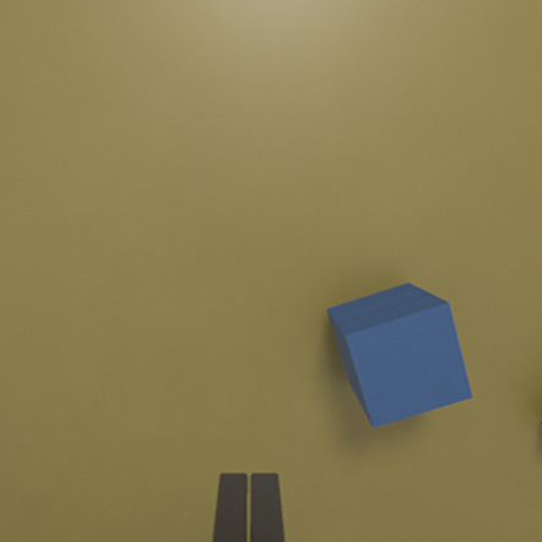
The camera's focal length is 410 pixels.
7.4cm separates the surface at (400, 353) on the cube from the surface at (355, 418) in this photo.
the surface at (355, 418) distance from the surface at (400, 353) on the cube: 7.4cm
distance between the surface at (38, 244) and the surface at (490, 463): 28.5cm
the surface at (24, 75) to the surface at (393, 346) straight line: 21.7cm
